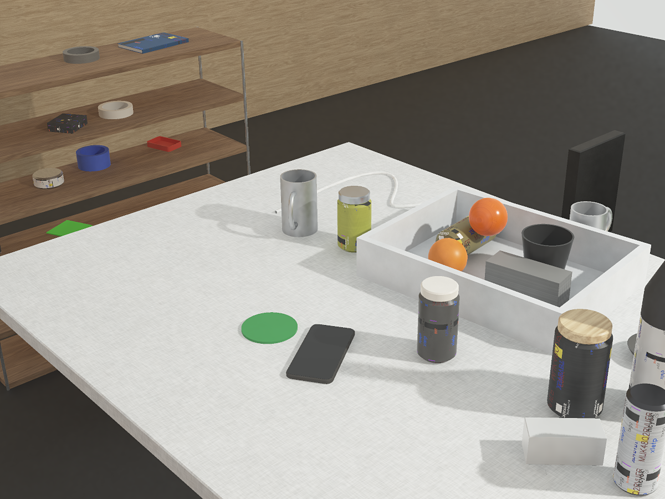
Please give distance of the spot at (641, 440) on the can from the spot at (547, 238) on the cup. Around 585 millimeters
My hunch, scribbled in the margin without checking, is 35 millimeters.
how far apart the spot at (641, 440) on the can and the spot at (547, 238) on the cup Around 585 millimeters
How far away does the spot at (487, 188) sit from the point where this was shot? Around 3956 millimeters
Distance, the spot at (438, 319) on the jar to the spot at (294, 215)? Around 499 millimeters
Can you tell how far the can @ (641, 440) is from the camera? Around 1093 millimeters
